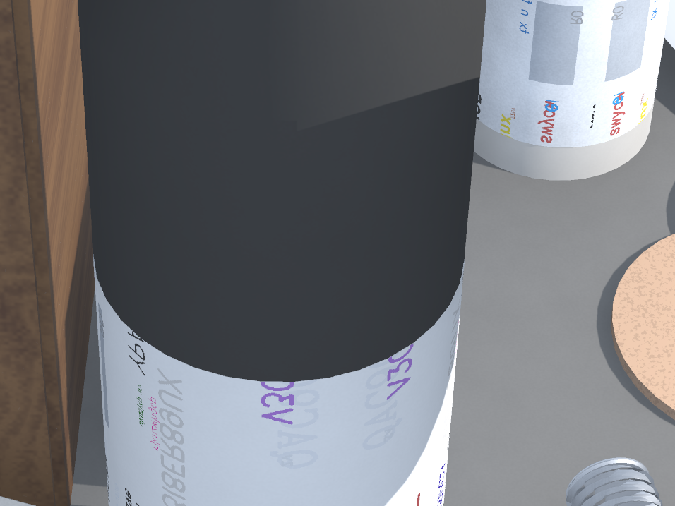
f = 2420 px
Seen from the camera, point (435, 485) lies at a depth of 60.7 cm.
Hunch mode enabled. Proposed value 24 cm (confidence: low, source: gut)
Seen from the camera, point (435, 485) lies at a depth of 60.7 cm.
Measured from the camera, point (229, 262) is 51.8 cm away.
